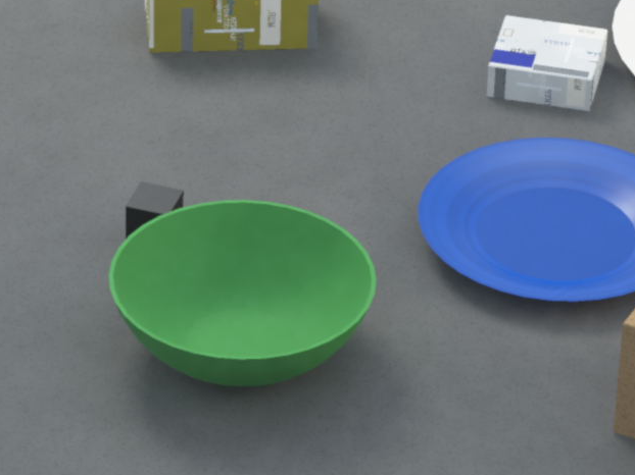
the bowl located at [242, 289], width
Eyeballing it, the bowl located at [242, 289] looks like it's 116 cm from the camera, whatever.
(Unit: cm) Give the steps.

Distance from the camera ≈ 280.1 cm
Opposite edges: (111, 293), (374, 293)
Size in pixels = 374 − 111 = 263 px
Focal length ≈ 4080 px
True size = distance from the camera × size in pixels / focal length = 280.1 × 263 / 4080 = 18.1 cm
